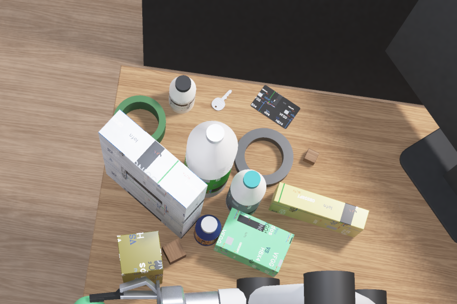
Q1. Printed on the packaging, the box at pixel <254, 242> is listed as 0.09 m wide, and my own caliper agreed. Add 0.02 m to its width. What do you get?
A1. It works out to 0.11 m.

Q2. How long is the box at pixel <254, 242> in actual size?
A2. 0.13 m end to end.

